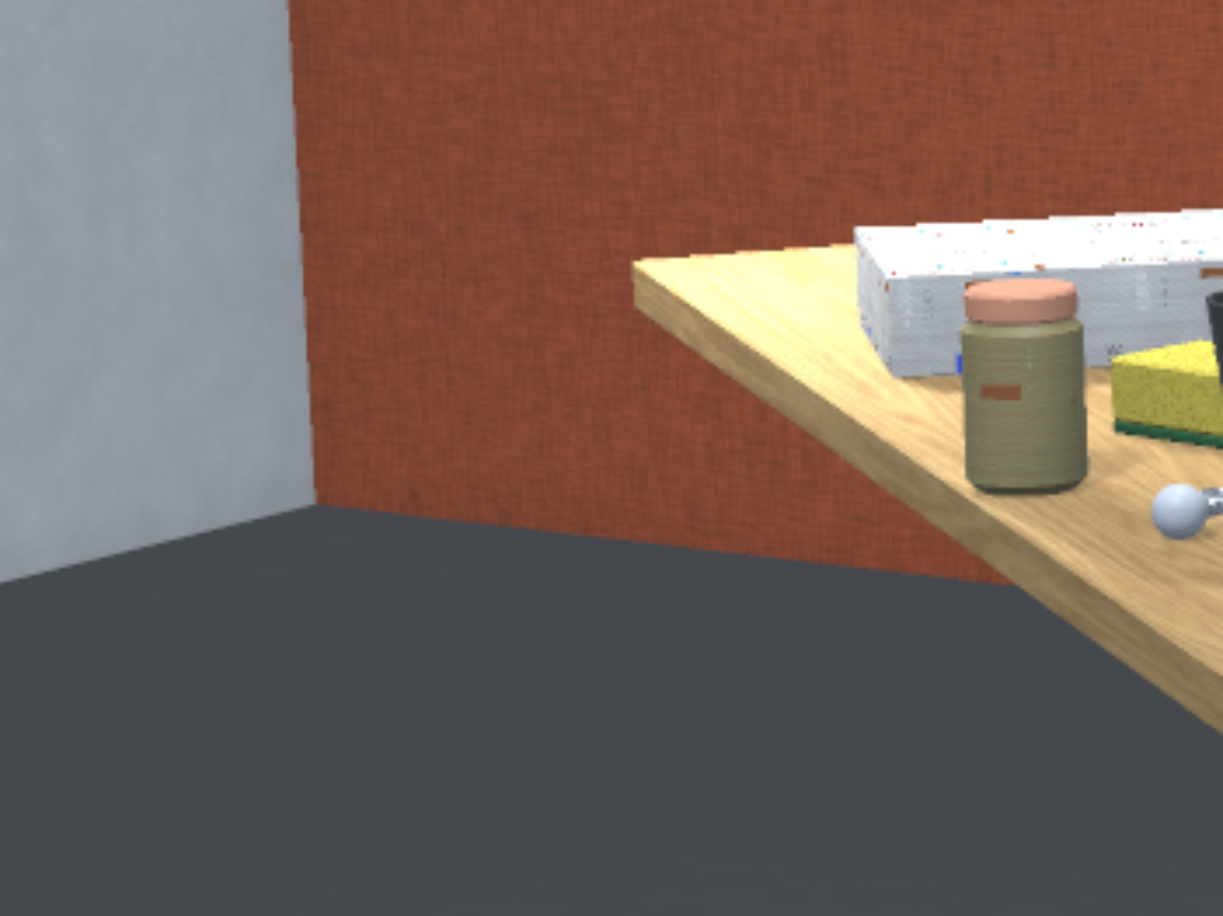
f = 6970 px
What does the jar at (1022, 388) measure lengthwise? approx. 0.11 m
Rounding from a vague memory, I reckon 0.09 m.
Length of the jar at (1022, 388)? approx. 0.11 m
